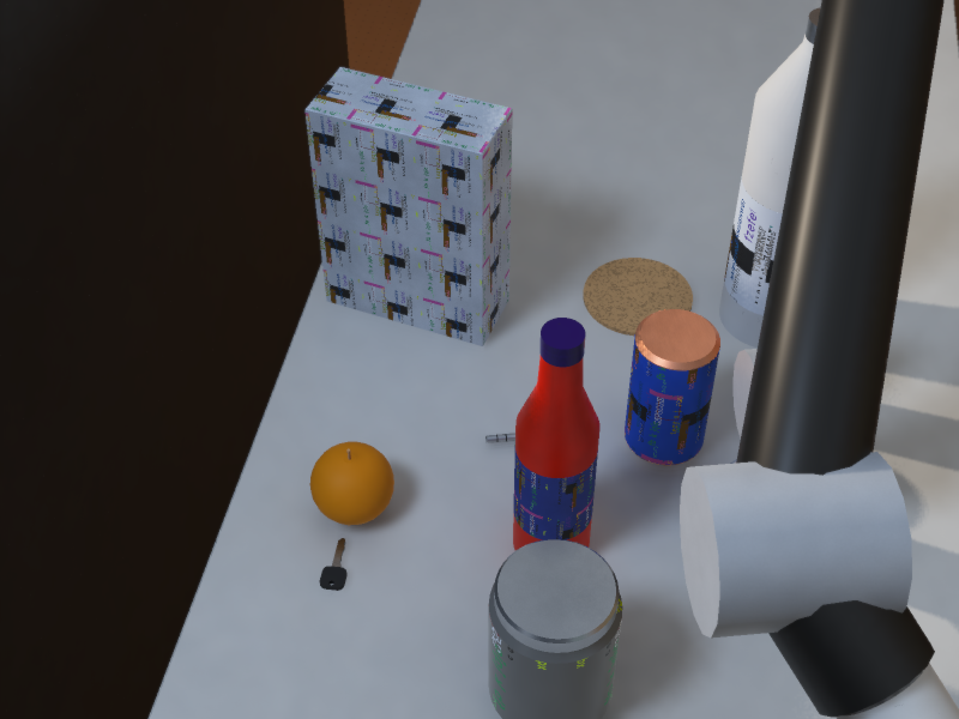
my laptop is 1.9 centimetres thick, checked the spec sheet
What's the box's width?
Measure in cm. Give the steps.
Depth ≈ 118.6 cm
Edges: (315, 205), (509, 208)
Span in pixels = sqrt((509 - 315)^2 + (208 - 205)^2) = 194 px
Focal length ≈ 1390 px
Real span = depth * span in pixels / focal length = 118.6 * 194 / 1390 = 16.6 cm
